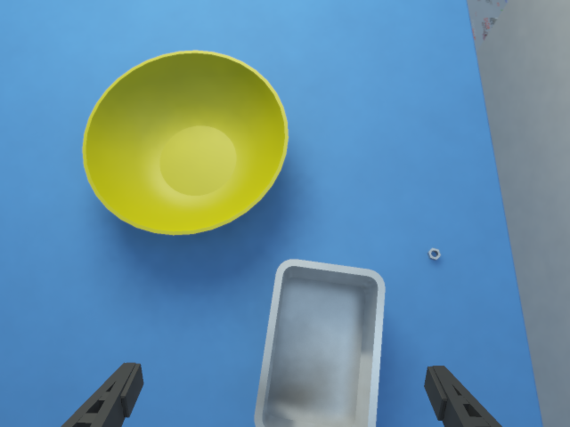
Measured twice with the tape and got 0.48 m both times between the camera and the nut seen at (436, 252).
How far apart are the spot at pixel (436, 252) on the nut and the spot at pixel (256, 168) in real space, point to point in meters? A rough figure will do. I get 0.24 m.
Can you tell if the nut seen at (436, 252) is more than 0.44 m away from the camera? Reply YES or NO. YES
